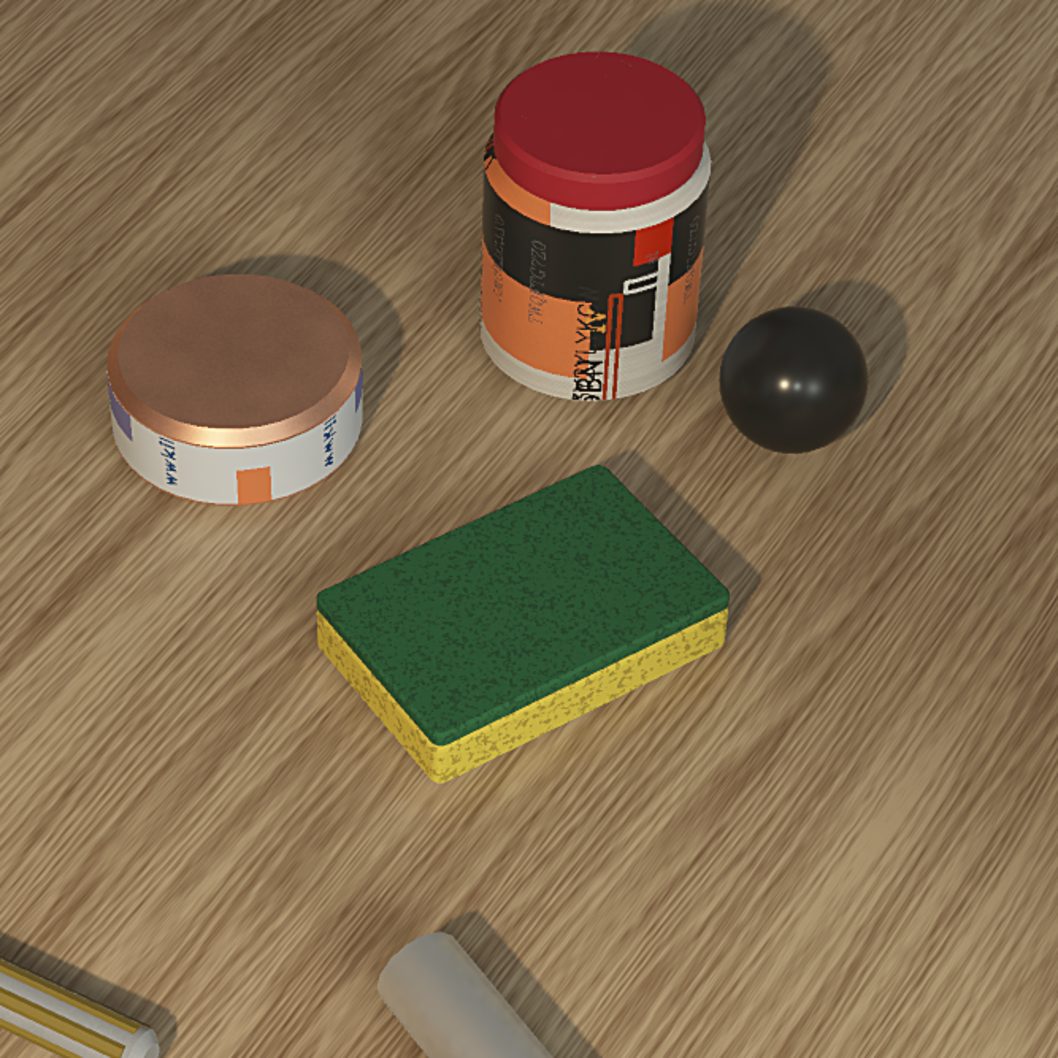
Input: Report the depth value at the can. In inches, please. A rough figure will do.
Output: 40 inches.
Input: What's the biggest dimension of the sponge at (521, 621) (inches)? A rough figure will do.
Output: 4 inches.
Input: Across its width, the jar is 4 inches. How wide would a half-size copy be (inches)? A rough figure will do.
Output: 2 inches.
